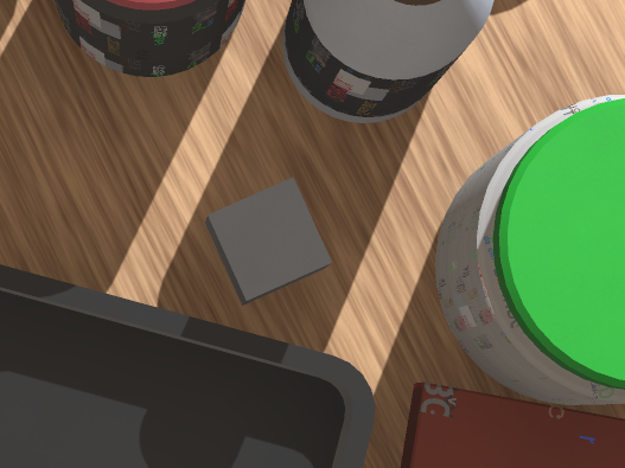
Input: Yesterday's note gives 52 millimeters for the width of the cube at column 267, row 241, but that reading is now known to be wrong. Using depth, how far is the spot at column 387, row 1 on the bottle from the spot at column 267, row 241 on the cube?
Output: 126 millimeters.
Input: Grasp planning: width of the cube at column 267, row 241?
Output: 31 millimeters.
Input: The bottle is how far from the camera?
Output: 595 millimeters.
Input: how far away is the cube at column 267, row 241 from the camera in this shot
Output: 696 millimeters.
